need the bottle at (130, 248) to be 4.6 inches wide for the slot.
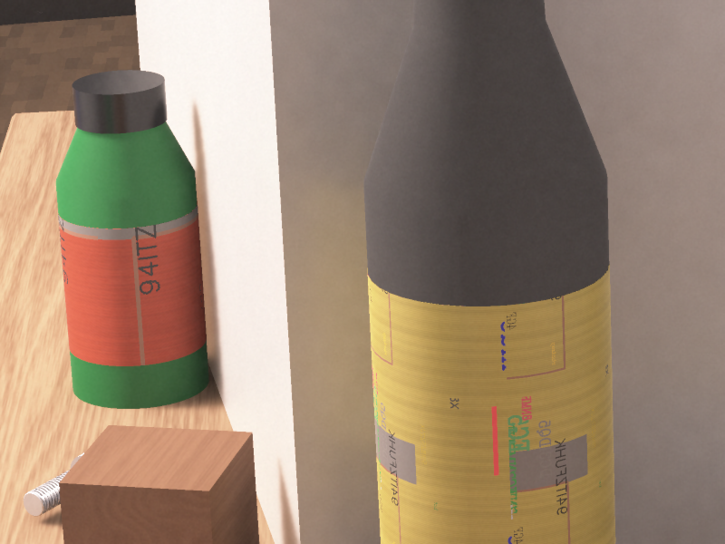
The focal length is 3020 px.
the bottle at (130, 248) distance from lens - 38.1 inches
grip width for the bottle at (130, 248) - 1.8 inches
